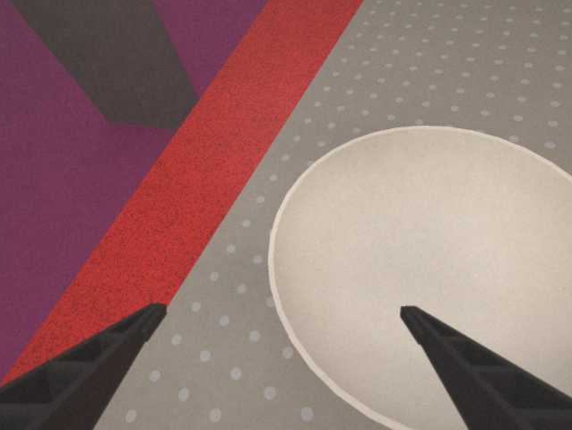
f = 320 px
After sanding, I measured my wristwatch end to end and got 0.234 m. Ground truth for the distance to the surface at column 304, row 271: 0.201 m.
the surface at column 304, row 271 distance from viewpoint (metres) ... 0.201
